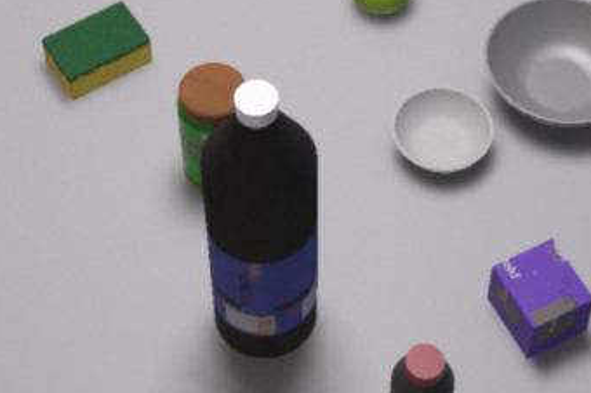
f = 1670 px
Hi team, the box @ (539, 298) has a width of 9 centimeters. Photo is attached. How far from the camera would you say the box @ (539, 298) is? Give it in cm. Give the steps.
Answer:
Actual size ≈ 9.0 cm, as given
Edge pixels: (502, 322), (577, 273)
Size in the image = √((577 - 502)² + (322 - 273)²) = 90 px
Distance = focal length × actual size / size in the image = 1670 × 9.0 / 90 = 167.0 cm
